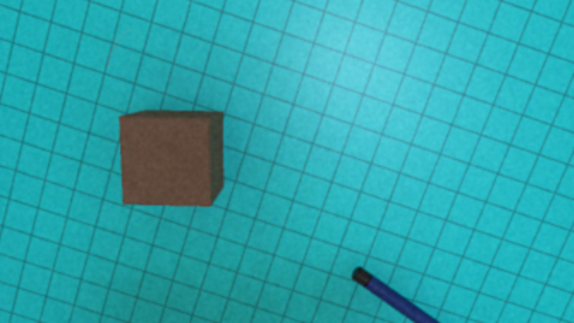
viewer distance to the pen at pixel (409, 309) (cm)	29.6
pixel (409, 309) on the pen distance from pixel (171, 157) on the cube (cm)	17
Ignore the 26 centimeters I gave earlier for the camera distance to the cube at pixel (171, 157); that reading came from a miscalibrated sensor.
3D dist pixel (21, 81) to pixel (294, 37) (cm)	16.3
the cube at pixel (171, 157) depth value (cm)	24.5
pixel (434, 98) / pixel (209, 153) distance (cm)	13.5
